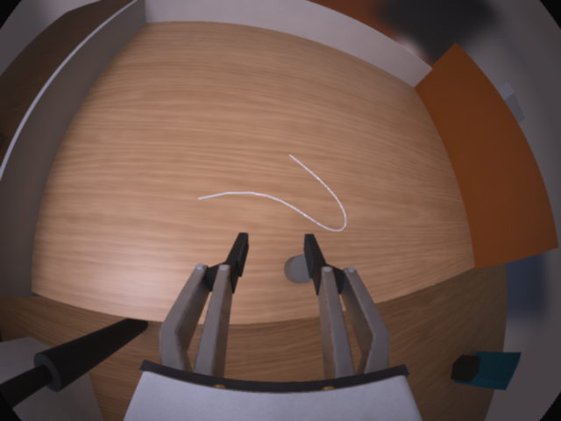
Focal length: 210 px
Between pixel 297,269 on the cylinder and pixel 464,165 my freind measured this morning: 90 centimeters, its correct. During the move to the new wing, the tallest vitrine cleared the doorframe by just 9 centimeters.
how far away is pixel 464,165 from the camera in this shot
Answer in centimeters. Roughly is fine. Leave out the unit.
65
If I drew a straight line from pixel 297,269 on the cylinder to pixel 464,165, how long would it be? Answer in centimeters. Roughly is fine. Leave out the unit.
90
